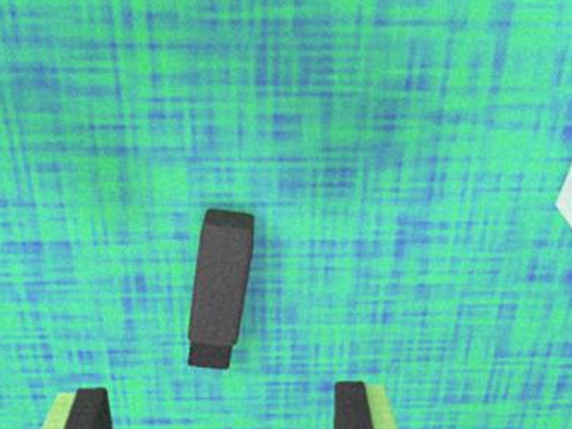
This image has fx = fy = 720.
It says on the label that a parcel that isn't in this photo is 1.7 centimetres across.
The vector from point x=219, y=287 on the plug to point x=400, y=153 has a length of 5.8 centimetres.
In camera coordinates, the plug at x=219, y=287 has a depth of 18.9 centimetres.
